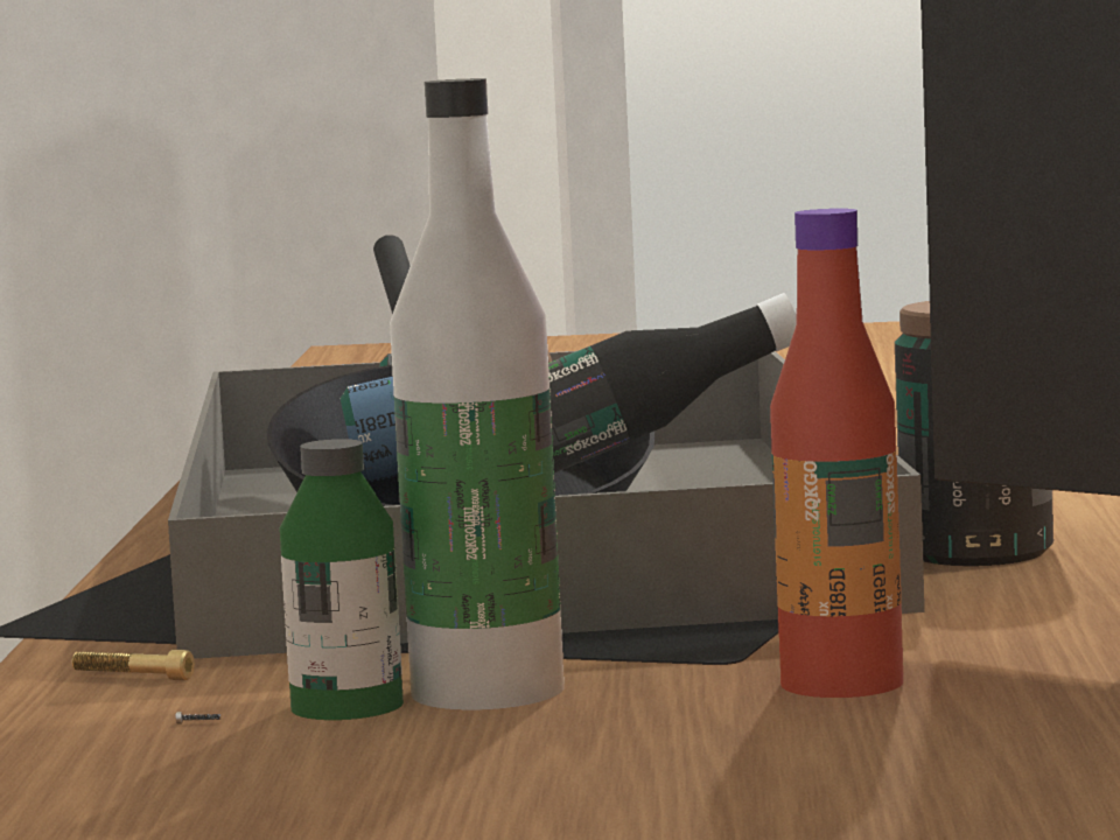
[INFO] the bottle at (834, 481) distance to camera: 1.42 m
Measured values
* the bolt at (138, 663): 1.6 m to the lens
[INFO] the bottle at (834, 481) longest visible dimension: 0.24 m
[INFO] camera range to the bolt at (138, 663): 1.6 m
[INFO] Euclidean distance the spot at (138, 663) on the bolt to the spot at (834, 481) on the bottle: 0.39 m
